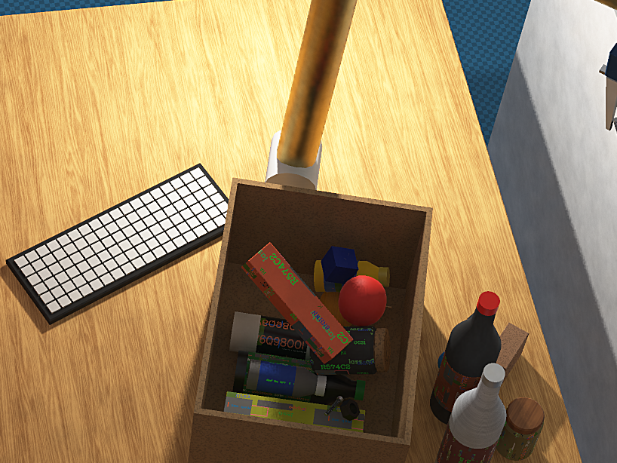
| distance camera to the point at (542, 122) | 12.1 feet |
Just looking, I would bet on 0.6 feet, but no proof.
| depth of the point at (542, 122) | 12.1 feet |
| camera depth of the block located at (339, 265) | 9.9 feet |
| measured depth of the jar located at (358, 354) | 9.7 feet |
